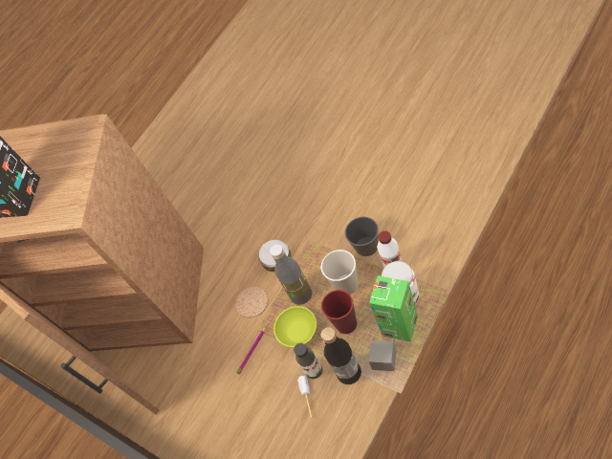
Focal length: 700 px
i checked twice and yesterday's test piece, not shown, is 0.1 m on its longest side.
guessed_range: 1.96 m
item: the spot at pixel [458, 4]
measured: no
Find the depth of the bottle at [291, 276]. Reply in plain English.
The distance between the lens and the bottle at [291, 276] is 1.68 m.
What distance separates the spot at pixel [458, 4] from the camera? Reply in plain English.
The range from the camera to the spot at pixel [458, 4] is 2.23 m.
